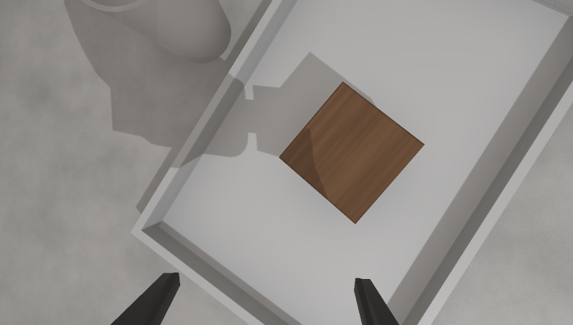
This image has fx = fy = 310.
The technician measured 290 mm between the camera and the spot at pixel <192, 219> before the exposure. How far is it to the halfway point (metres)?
0.145 m

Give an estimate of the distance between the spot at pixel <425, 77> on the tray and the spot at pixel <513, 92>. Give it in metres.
0.068 m

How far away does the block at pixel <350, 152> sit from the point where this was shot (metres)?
0.201 m

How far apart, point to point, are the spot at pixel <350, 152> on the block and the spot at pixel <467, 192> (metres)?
0.117 m

